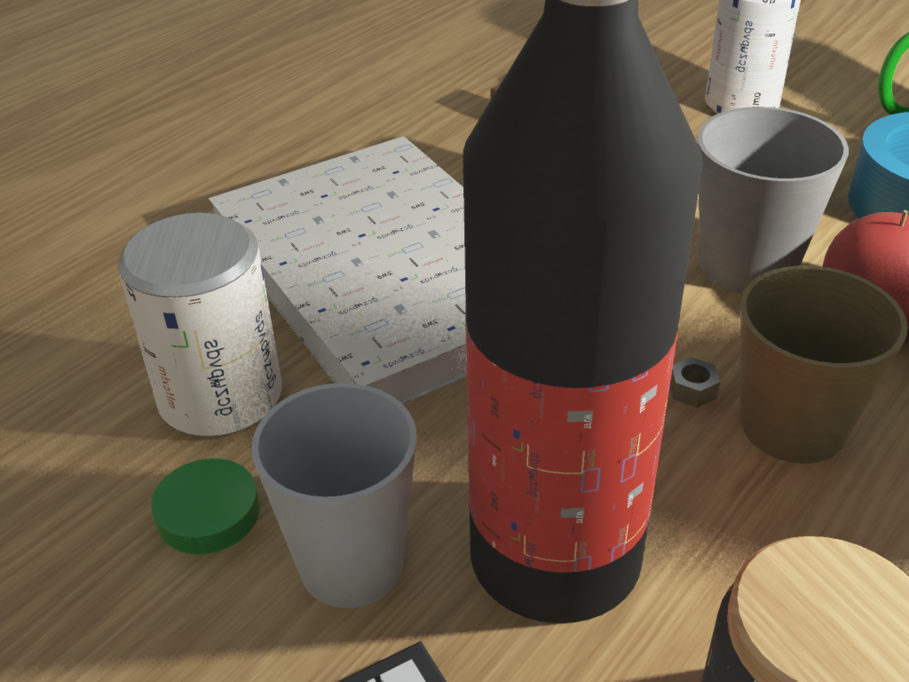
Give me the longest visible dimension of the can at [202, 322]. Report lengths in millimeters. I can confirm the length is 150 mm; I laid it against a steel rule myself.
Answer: 150 millimeters
